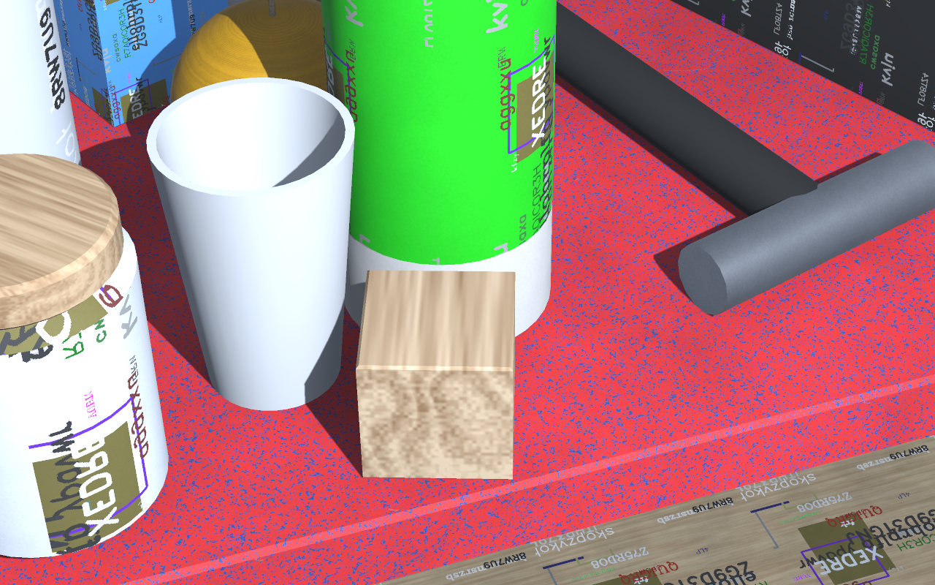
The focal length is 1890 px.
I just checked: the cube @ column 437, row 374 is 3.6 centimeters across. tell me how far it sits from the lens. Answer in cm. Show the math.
True span ≈ 3.6 cm (from the question)
Edge pixels: (356, 373), (514, 375)
Apparent span = √((514 - 356)² + (375 - 373)²) = 158 px
Depth = focal length × true span / apparent span = 1890 × 3.6 / 158 = 43.1 cm
